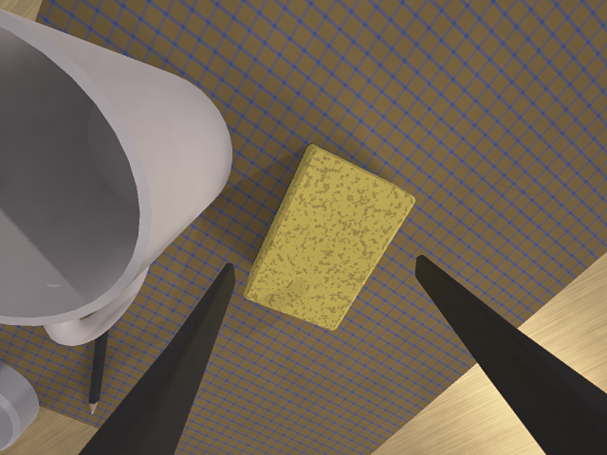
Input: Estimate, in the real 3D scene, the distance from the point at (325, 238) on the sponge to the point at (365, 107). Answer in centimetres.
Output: Roughly 8 cm in a straight line.
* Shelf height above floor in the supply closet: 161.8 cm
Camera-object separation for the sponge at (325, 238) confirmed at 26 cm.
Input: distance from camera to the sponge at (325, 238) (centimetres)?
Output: 26 cm from the camera.
